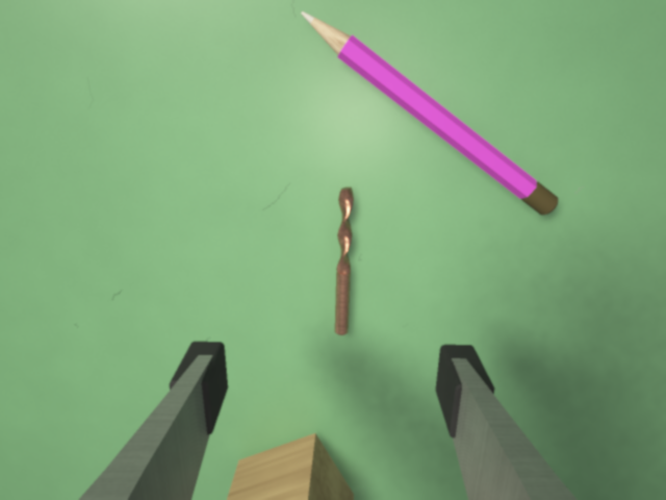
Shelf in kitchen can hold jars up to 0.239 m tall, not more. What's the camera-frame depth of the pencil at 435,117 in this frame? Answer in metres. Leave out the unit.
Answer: 0.158
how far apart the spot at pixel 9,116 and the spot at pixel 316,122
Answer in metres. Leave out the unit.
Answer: 0.118
